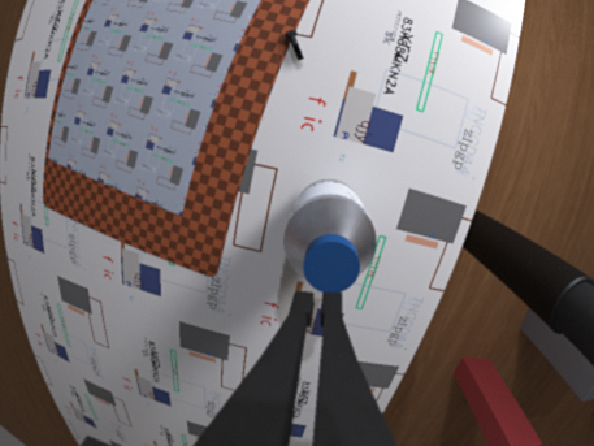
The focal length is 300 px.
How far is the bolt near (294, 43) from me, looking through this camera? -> 228 millimeters
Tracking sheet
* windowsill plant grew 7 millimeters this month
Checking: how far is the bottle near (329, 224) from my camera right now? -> 171 millimeters
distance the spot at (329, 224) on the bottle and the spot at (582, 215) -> 1442 millimeters
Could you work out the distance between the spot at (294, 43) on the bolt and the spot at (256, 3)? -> 60 millimeters
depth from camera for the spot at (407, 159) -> 255 millimeters
